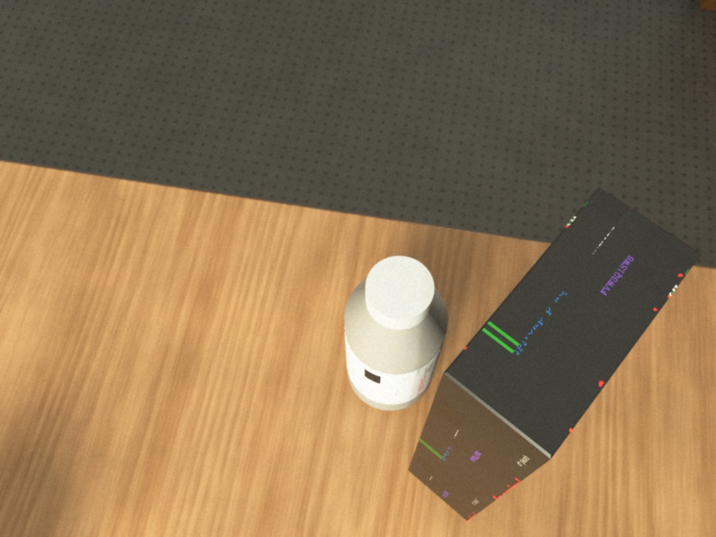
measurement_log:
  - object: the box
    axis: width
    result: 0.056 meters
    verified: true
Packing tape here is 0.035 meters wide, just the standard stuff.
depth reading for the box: 0.319 meters
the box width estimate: 0.056 meters
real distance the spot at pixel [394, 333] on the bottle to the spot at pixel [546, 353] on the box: 0.143 meters
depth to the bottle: 0.448 meters
